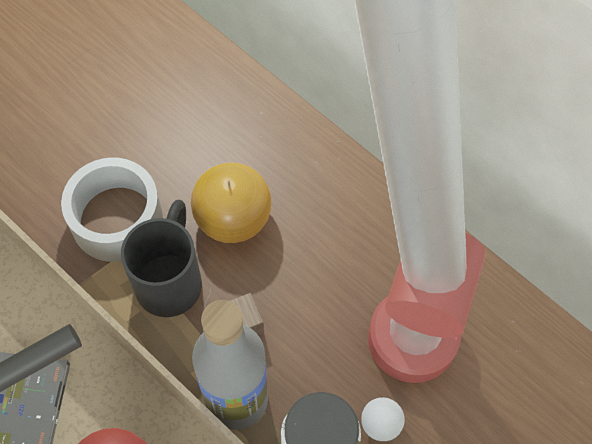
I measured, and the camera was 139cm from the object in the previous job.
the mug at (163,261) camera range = 94cm.
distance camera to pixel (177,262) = 94cm.
